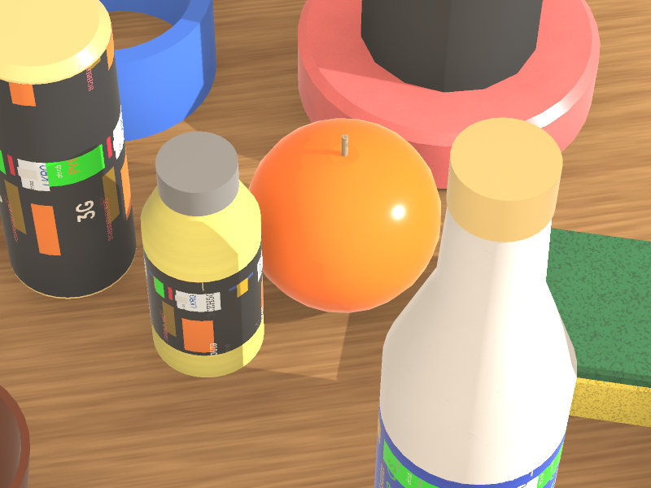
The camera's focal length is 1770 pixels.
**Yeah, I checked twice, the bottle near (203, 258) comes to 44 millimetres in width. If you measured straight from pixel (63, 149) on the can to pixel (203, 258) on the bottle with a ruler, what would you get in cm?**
~6.7 cm

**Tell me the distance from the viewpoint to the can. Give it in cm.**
~65.8 cm

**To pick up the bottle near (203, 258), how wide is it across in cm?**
4.4 cm

